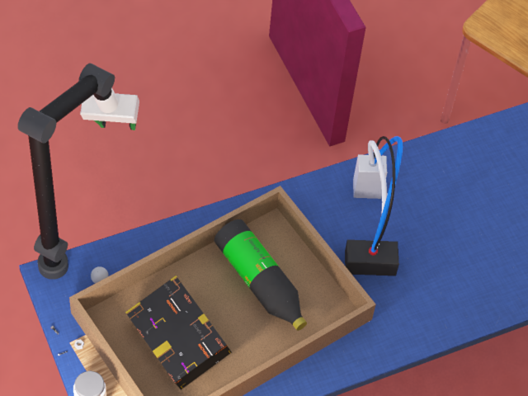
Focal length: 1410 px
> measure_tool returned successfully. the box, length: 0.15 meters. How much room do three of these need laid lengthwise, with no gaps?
0.45 meters
